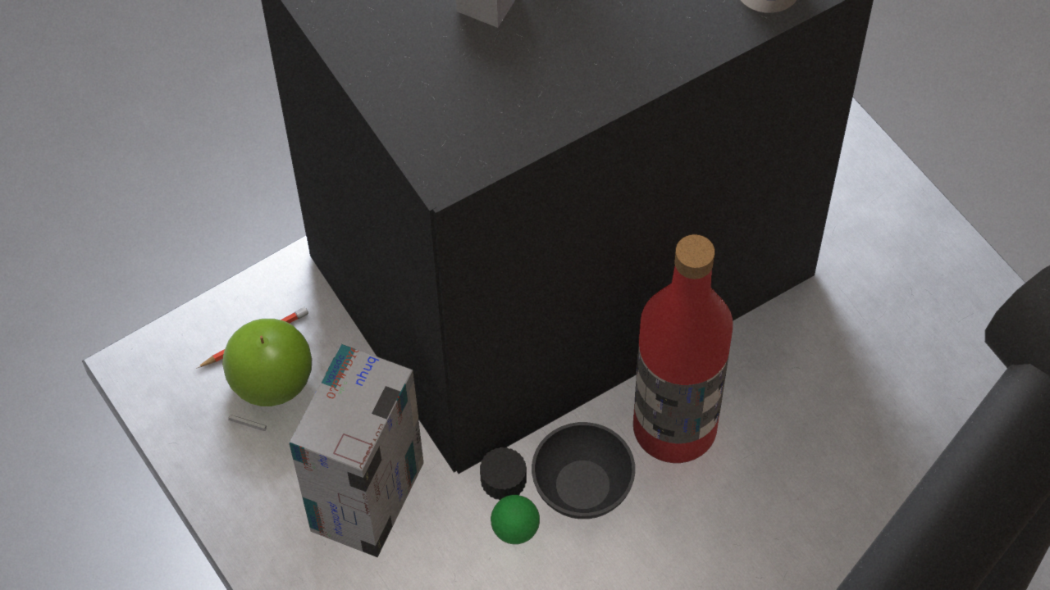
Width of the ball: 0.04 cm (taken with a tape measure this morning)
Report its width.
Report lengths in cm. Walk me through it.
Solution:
0.04 cm can't be right, so I'll go by the picture.
Distance ≈ 180.4 cm
Endpoints: (490, 519), (539, 519)
Size in the image = 539 − 490 = 49 px
Focal length ≈ 2100 px
Physical size = distance × size in the image ÷ focal length = 180.4 × 49 ÷ 2100 = 4.2 cm
